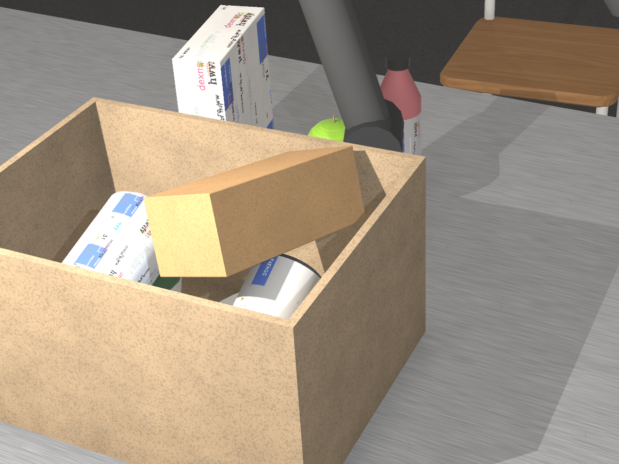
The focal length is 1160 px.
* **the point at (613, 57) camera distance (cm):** 293
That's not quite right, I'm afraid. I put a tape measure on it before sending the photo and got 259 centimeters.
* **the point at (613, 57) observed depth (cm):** 259
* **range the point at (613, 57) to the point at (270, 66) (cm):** 119
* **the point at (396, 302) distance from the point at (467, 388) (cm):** 11
